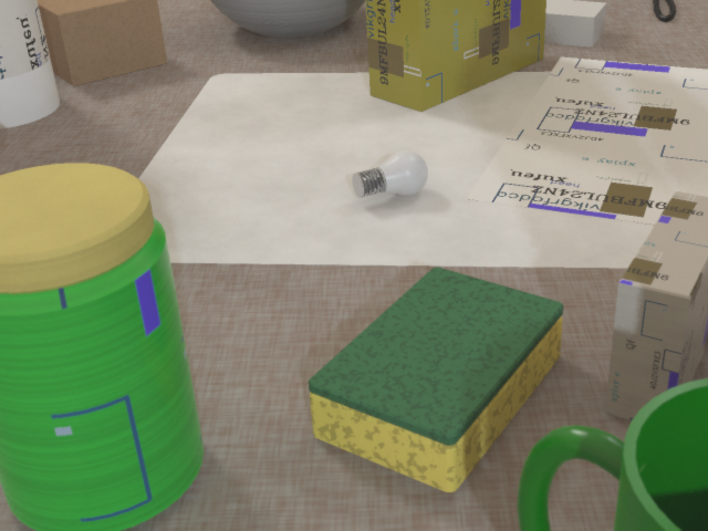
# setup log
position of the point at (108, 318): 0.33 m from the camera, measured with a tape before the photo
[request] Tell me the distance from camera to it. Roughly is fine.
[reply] 0.33 m
